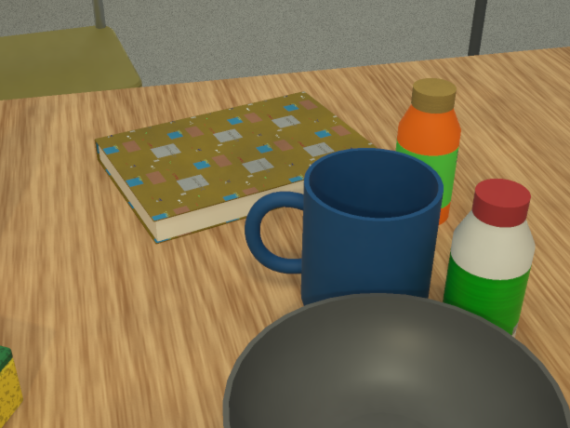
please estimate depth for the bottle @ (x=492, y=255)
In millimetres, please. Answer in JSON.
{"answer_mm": 439}
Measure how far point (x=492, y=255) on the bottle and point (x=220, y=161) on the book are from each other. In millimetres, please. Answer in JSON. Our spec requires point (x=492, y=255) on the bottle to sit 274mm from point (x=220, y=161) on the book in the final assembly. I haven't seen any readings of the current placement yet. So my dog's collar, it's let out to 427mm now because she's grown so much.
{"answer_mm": 262}
